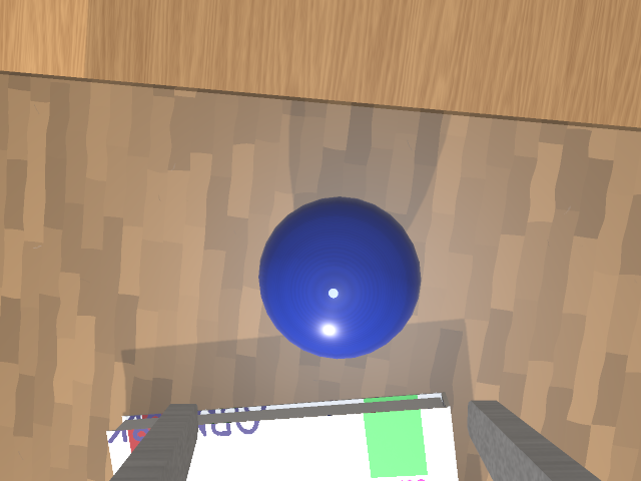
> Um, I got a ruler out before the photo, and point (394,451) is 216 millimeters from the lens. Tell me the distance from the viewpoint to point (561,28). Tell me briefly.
Point (561,28) is at a depth of 821 millimeters.
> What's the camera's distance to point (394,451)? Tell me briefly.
Measured from the camera, point (394,451) is 216 millimeters away.
